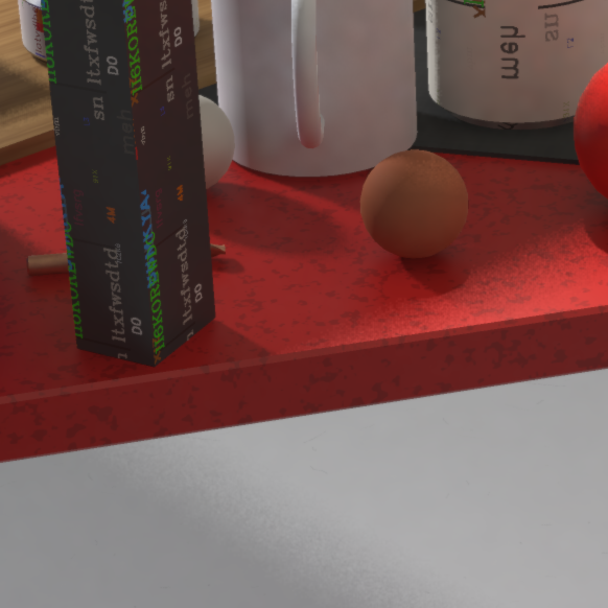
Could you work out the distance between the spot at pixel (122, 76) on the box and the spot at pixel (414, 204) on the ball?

~149 mm

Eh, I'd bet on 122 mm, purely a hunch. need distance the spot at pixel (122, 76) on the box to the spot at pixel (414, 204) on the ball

~149 mm

